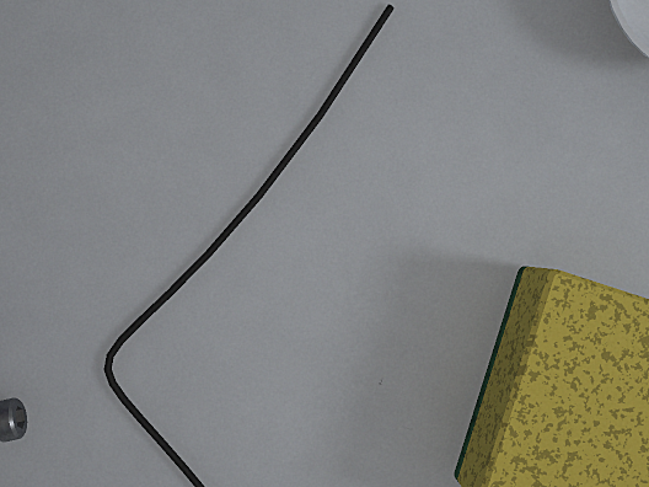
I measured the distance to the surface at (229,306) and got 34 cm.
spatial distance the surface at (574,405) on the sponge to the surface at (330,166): 16 cm
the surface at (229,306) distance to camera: 34 cm
